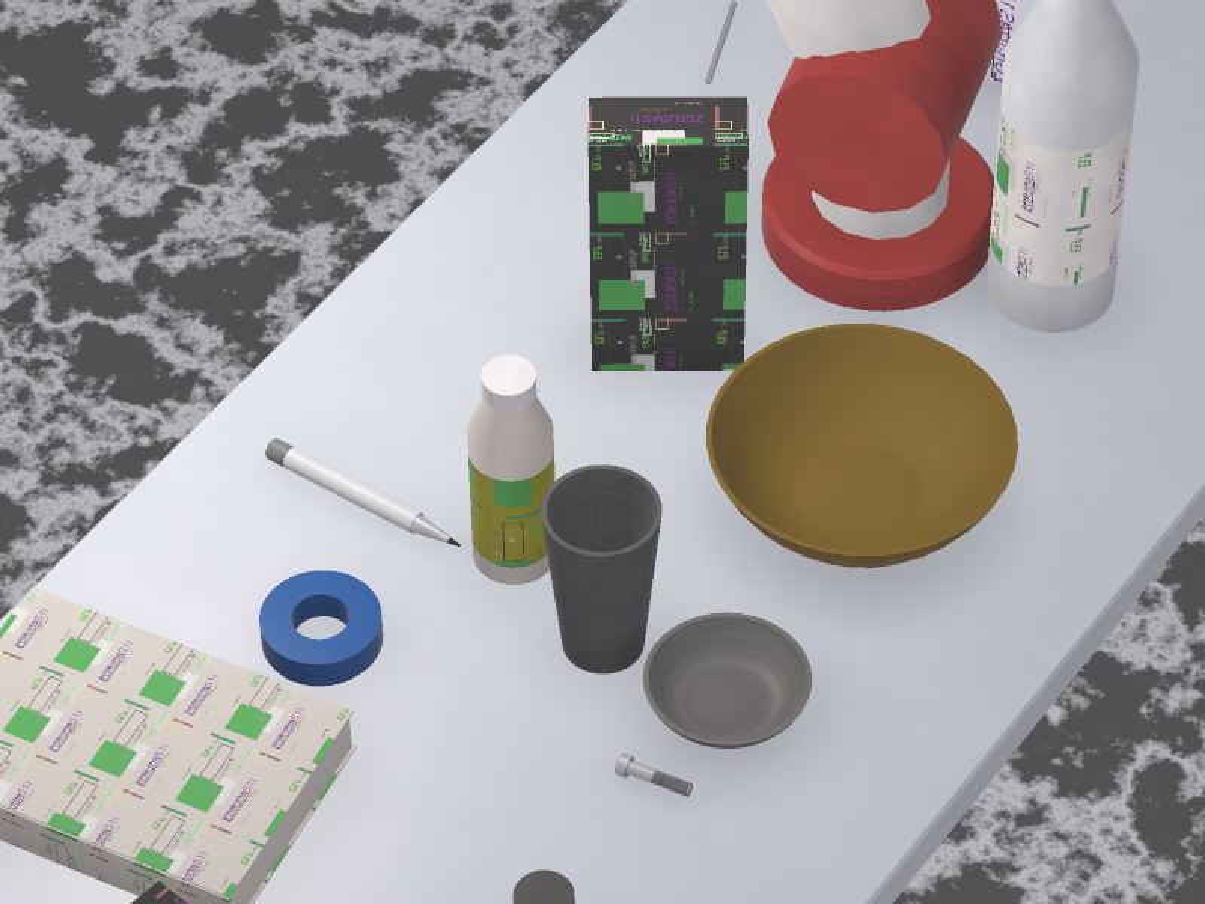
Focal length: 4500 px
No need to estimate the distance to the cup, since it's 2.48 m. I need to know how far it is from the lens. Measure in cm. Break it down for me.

Distance = 248.0 cm (as stated)
There's nothing to calculate: the depth is 248.0 cm.
